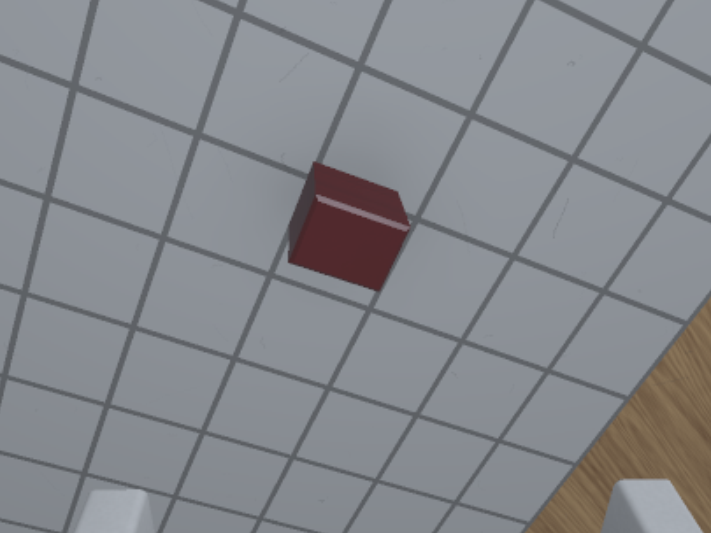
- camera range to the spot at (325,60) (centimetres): 22.1
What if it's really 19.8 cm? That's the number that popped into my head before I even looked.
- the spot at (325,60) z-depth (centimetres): 22.1
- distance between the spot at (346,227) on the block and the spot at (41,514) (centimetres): 21.9
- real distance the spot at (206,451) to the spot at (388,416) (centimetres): 8.5
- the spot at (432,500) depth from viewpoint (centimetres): 32.1
